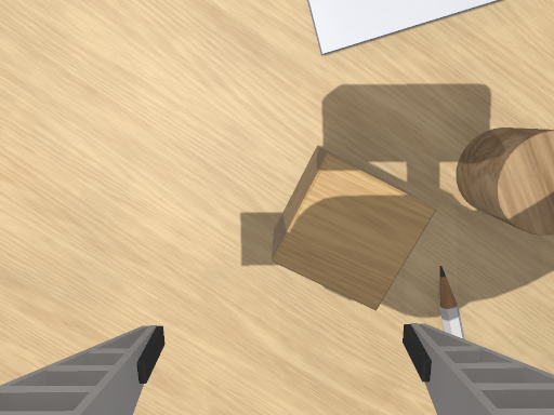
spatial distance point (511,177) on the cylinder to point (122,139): 18.4 centimeters
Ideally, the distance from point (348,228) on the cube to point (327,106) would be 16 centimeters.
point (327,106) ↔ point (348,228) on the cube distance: 7.2 centimeters
